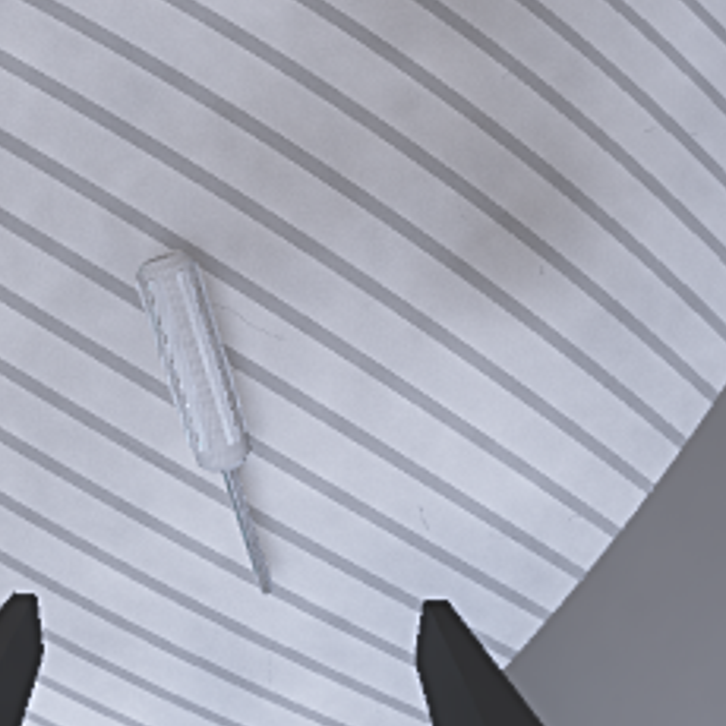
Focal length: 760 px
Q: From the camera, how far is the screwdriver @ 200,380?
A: It's roughly 0.24 m from the lens.
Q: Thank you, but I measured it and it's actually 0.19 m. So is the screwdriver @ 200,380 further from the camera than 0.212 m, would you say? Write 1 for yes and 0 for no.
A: 0
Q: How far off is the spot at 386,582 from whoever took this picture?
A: That's 0.234 m.
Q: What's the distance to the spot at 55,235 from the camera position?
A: That's 0.188 m.
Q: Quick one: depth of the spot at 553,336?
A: 0.221 m from the camera.
